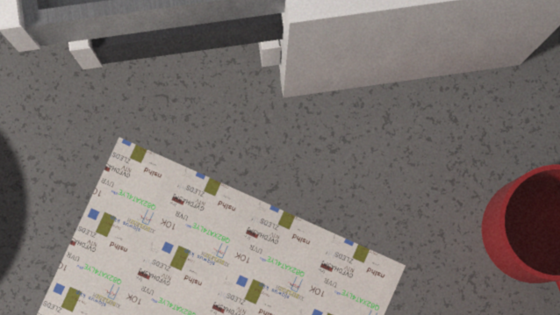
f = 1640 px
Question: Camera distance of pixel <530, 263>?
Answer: The depth is 43 inches.

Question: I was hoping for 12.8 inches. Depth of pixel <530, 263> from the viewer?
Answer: Approximately 43 inches.

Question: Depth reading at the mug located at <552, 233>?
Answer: Somewhere near 43.1 inches.

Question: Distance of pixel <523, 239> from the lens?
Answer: Approximately 43.1 inches.

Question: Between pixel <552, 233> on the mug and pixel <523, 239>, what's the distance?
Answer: Approximately 0.8 inches.

